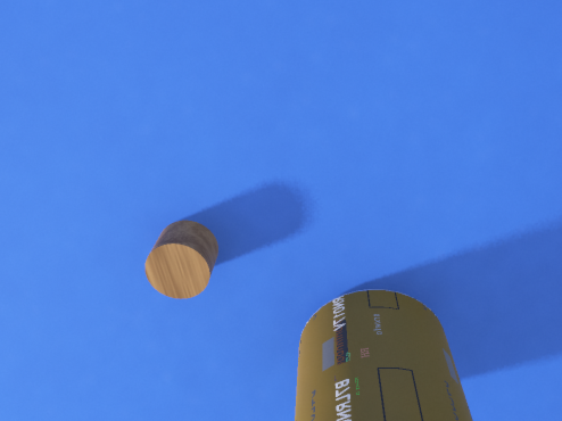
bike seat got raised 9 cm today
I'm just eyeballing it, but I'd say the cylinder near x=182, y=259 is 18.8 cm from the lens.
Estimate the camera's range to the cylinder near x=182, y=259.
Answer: around 23 cm
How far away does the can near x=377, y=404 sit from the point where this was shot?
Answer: around 18.6 cm
